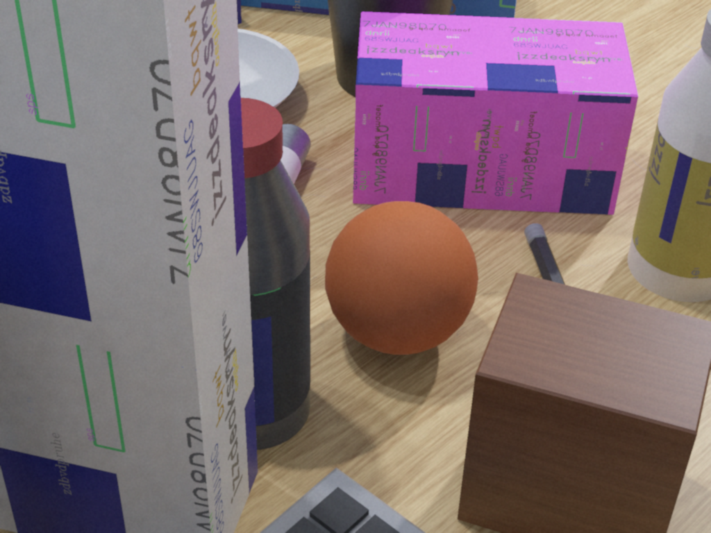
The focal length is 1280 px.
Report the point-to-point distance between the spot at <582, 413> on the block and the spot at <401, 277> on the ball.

about 112 mm

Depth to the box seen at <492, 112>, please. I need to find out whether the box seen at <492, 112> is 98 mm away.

about 604 mm

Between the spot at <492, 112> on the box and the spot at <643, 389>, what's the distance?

about 203 mm

